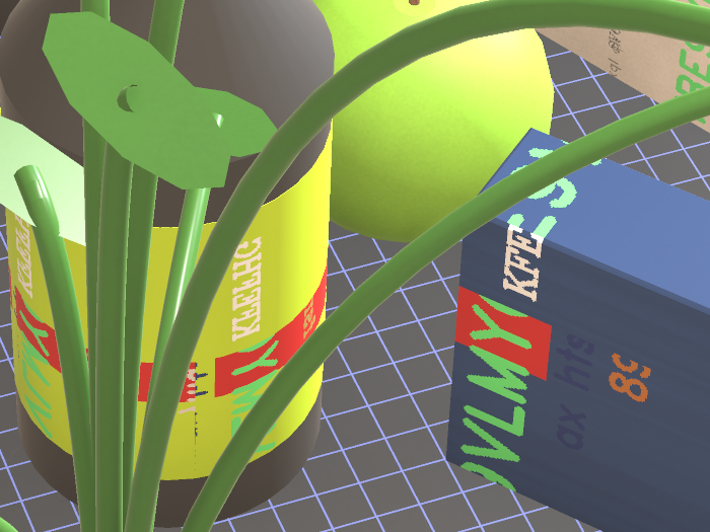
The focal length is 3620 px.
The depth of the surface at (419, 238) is 0.508 m.
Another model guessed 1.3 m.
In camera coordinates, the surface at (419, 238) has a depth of 0.508 m.
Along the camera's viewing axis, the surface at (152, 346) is 0.694 m out.
